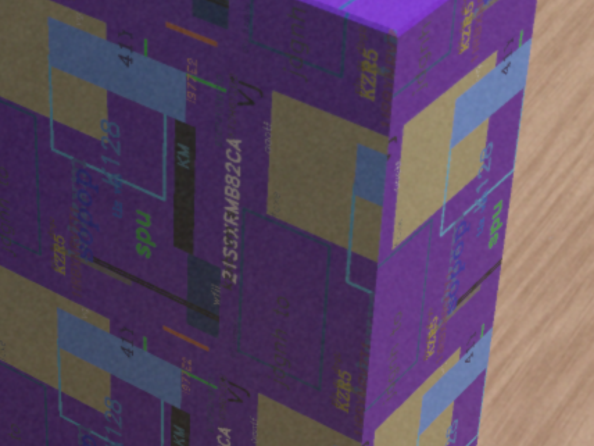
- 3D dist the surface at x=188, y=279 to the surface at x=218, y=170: 3 centimeters
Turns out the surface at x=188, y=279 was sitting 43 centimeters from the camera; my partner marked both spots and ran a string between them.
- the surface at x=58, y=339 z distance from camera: 47 centimeters
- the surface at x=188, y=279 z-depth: 43 centimeters
